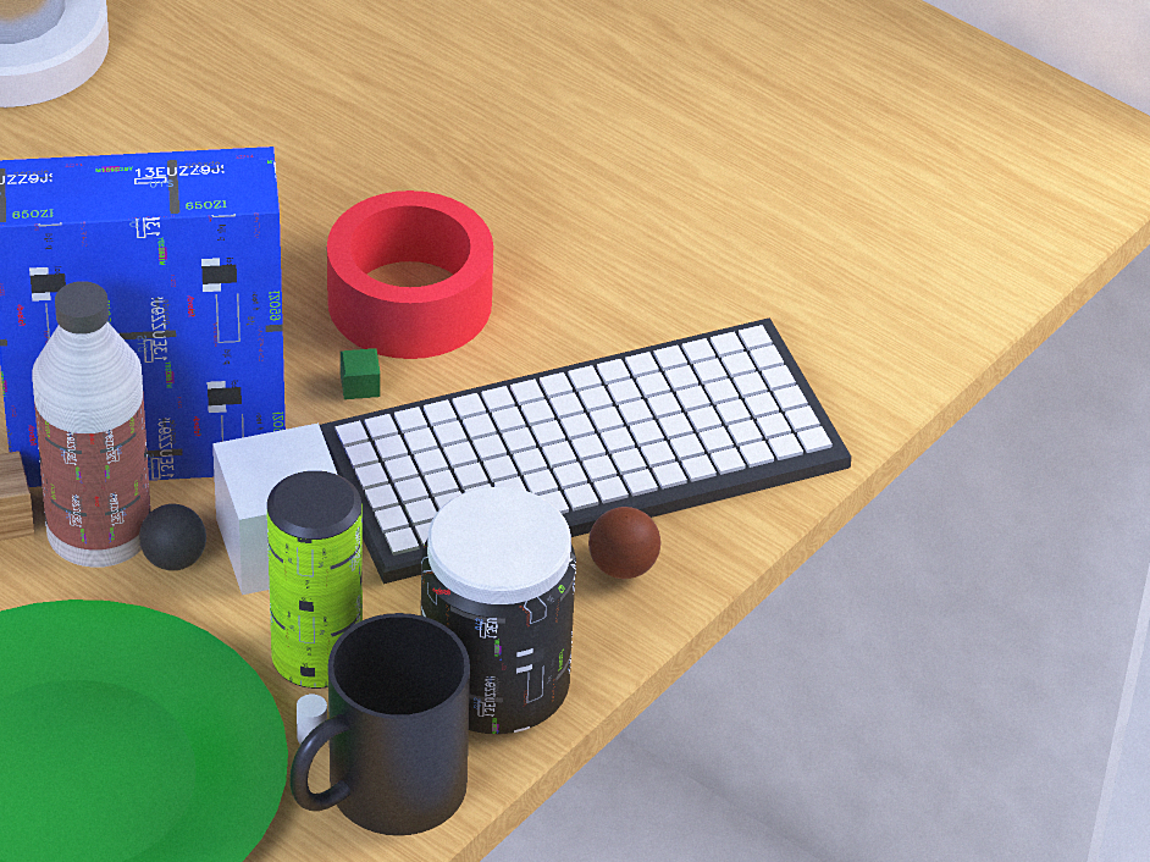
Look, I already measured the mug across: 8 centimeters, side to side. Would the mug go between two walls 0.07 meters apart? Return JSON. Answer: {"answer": false}
